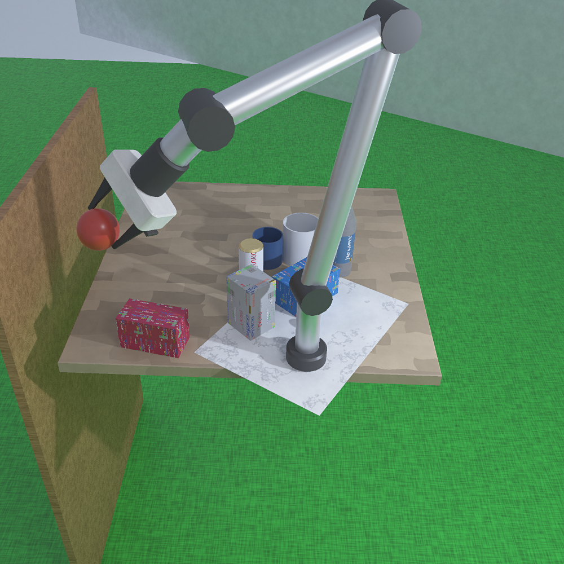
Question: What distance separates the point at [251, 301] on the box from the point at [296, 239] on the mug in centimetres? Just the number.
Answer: 28.1

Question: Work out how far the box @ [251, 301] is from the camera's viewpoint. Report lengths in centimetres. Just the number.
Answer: 126

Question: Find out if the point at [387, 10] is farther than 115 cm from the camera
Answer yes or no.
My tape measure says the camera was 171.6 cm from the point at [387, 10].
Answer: yes

